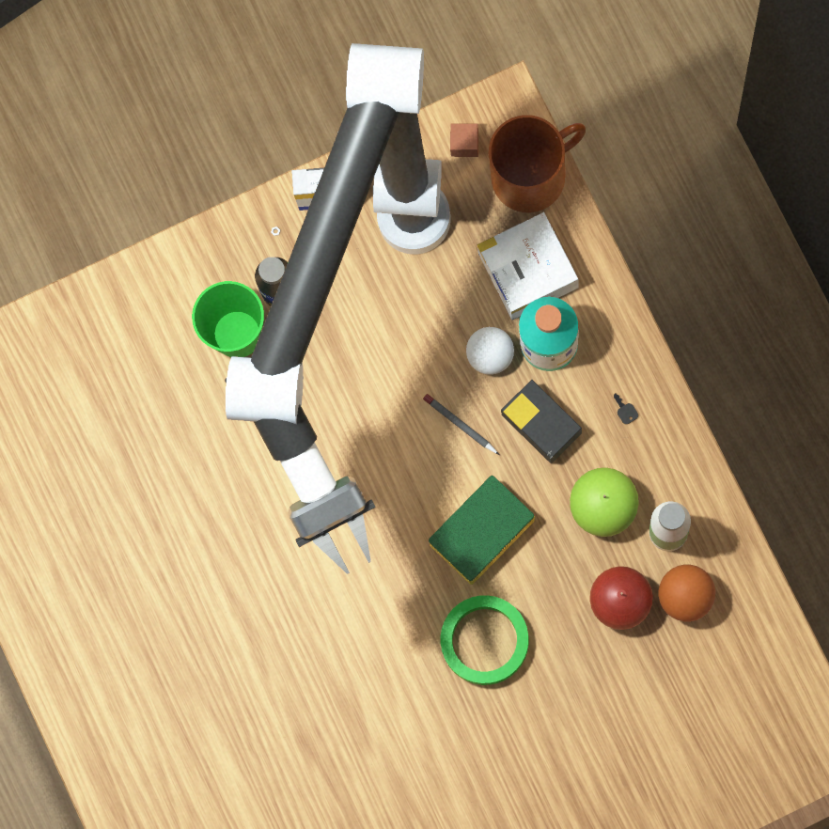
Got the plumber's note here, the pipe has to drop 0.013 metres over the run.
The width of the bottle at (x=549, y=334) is 0.07 metres.
